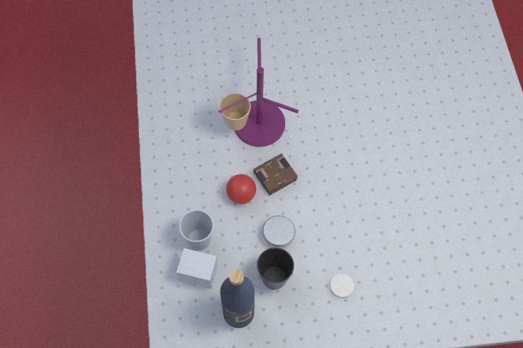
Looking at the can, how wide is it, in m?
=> 0.08
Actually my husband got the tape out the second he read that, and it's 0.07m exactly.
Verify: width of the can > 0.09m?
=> No.
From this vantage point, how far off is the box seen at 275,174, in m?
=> 1.57
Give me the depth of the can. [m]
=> 1.5
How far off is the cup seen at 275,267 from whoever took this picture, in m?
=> 1.5
